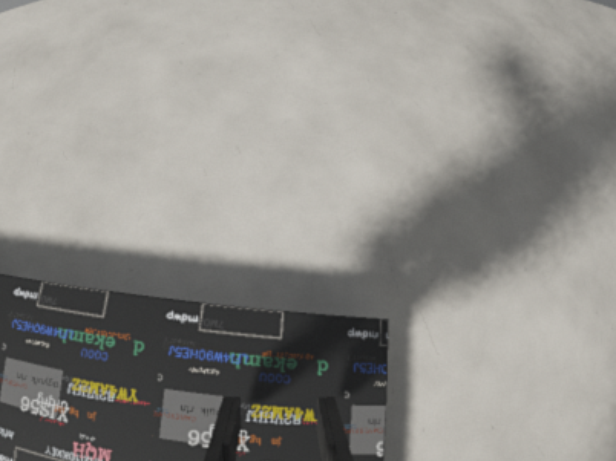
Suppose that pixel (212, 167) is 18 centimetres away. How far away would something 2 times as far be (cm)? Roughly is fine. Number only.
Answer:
36
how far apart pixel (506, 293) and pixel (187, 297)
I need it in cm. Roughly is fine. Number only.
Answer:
14
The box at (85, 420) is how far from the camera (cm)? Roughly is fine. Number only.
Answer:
11
